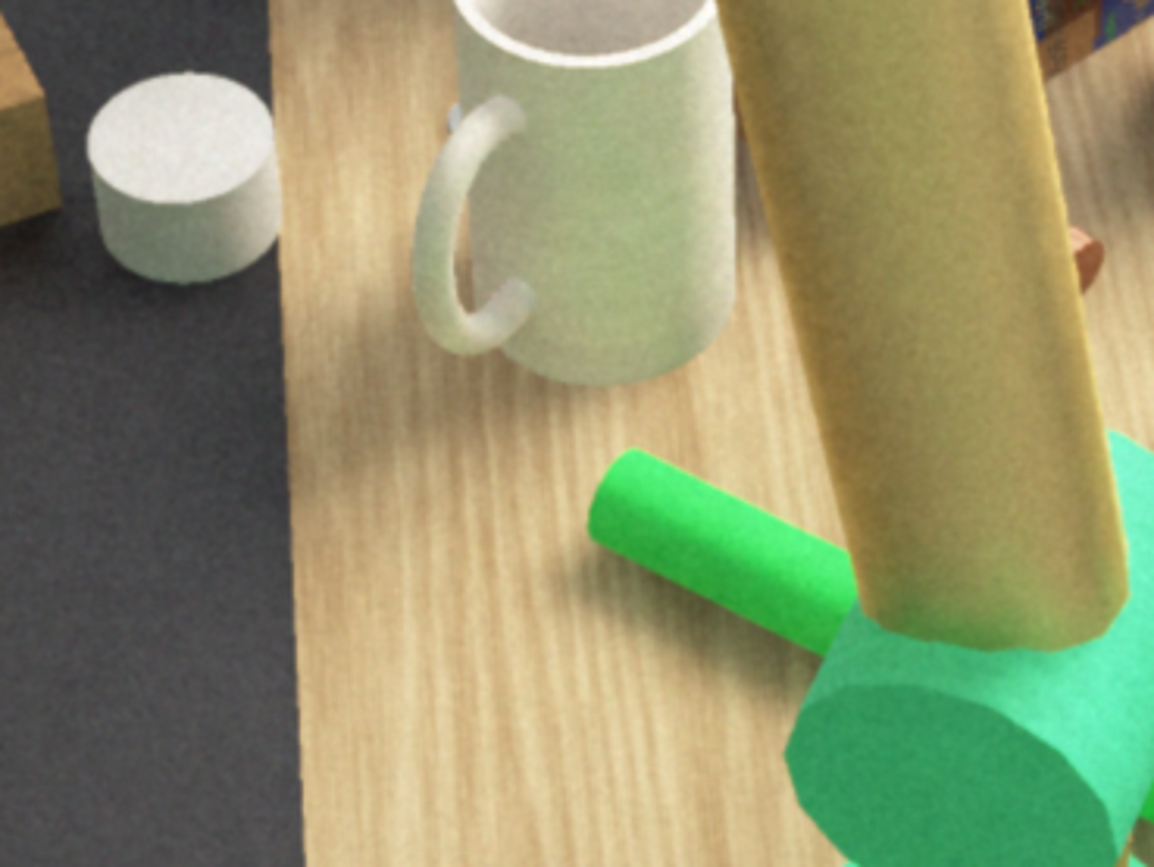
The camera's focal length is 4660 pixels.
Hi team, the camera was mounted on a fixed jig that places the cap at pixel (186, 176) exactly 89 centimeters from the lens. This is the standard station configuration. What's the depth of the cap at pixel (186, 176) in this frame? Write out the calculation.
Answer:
Depth = 89.0 cm (your figure)
No estimate is needed, so the answer is 89.0 cm.
